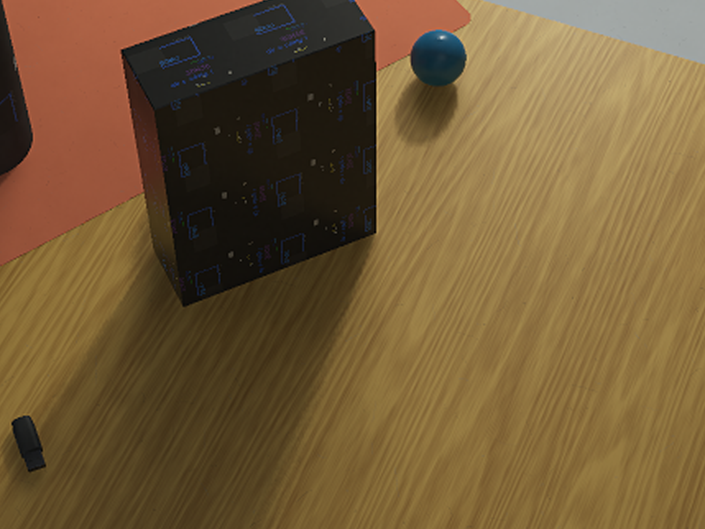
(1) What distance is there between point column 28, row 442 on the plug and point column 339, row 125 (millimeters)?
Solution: I'd say 291 millimetres.
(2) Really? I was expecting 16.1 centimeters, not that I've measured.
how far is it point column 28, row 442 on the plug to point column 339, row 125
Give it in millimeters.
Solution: About 291 millimetres apart.
